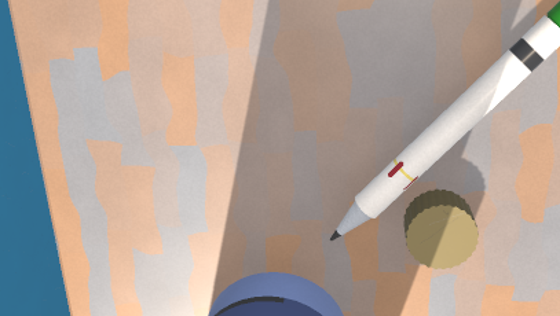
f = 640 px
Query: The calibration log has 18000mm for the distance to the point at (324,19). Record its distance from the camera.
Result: Roughly 192mm. The 18000mm figure must have the wrong number or unit.
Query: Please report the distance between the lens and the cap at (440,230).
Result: 200mm.
